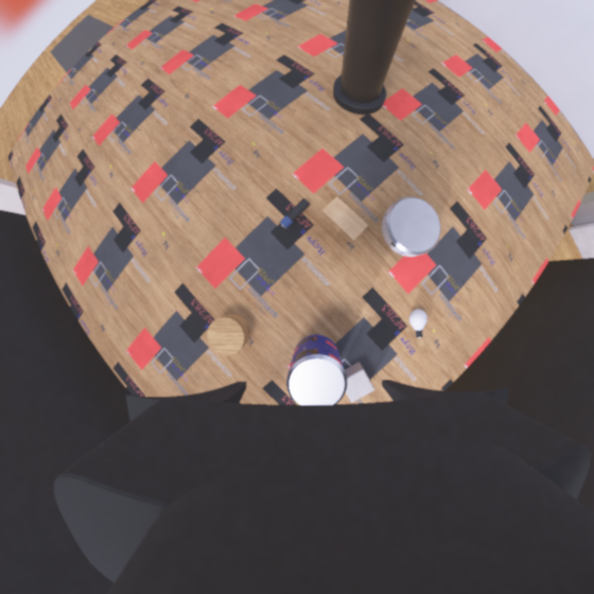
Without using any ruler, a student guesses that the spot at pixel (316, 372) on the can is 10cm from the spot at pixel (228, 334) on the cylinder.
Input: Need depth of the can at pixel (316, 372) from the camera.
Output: 28.3cm
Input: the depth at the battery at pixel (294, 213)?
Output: 38.3cm
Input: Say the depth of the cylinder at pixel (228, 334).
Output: 37cm
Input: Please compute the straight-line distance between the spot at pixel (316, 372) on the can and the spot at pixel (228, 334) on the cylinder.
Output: 14.6cm
